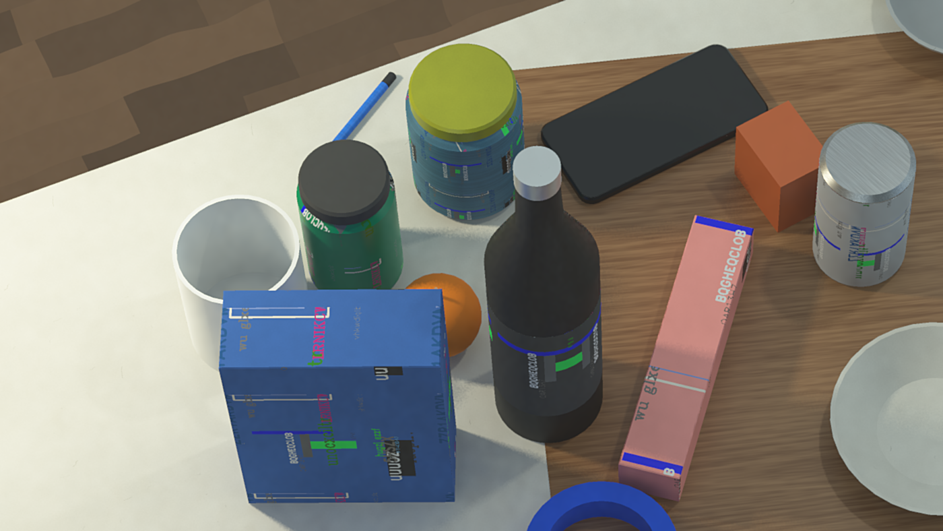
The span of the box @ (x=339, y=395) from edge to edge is 16 cm.
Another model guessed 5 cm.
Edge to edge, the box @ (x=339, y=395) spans 16 cm.
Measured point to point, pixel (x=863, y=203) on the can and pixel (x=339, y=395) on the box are 39 cm apart.
